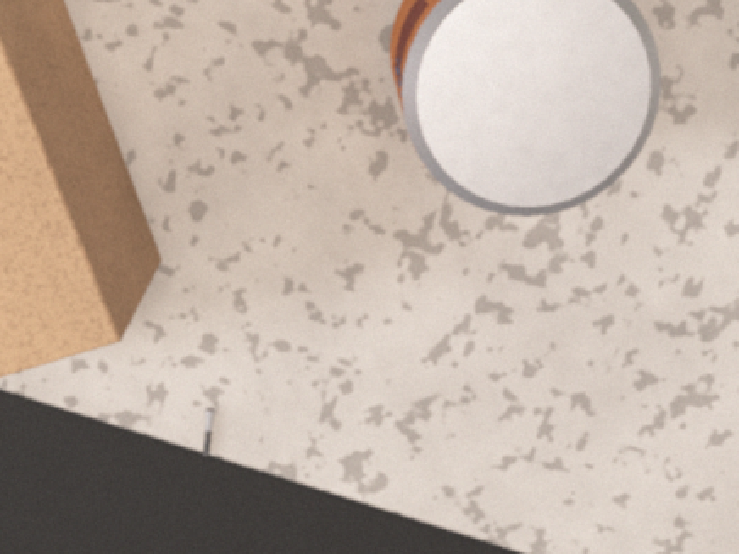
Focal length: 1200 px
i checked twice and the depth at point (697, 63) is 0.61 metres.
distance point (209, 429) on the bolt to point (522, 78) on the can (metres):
0.293
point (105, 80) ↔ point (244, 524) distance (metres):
1.451
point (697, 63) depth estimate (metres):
0.61
